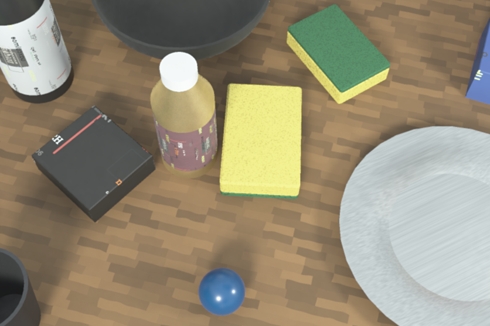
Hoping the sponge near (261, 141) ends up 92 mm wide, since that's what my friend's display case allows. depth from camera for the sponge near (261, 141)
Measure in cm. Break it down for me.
Real span ≈ 7.3 cm
Edges: (223, 139), (300, 143)
Span in the image = sqrt((300 - 223)^2 + (143 - 139)^2) = 77 px
Focal length ≈ 670 px
Depth = focal length * real span / span in the image = 670 * 7.3 / 77 = 63.5 cm
